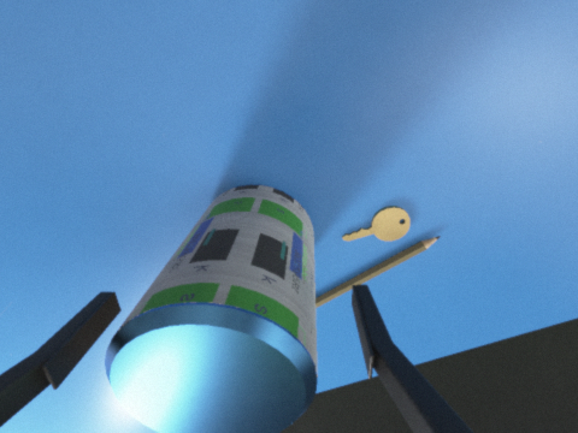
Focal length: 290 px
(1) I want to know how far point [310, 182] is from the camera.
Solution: about 18.1 cm
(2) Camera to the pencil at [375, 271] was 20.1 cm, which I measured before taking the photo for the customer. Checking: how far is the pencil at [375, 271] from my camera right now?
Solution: 20.1 cm
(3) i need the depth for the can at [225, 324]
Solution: about 8.8 cm
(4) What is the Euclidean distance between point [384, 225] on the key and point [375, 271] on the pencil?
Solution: about 3.5 cm
